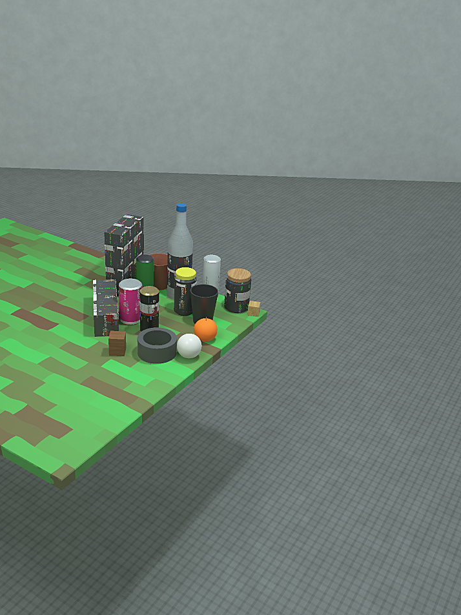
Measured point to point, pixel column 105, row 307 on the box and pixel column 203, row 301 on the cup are 0.28 m apart.
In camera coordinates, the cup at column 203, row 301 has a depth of 1.85 m.
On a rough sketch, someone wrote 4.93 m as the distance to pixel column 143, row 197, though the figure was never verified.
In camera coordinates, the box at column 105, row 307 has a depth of 1.82 m.
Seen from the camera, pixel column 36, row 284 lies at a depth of 2.06 m.
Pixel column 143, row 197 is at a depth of 4.66 m.
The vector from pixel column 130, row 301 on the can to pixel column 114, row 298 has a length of 0.06 m.
